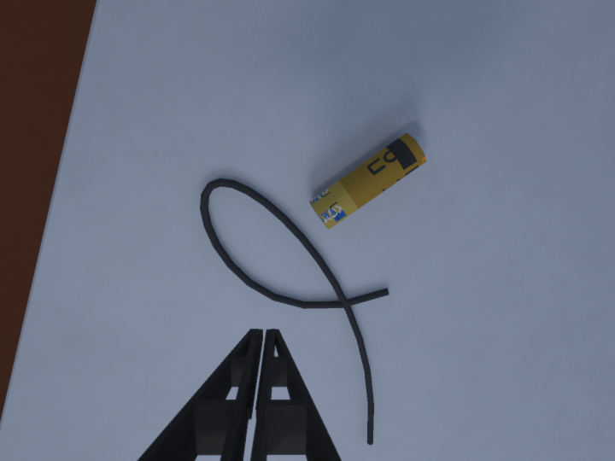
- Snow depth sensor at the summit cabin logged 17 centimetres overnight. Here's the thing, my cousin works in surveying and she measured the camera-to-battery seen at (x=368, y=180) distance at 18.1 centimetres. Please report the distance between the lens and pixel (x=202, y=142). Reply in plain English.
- The camera is 18.1 centimetres from pixel (x=202, y=142).
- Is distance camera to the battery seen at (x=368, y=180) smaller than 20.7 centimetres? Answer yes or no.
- Yes.
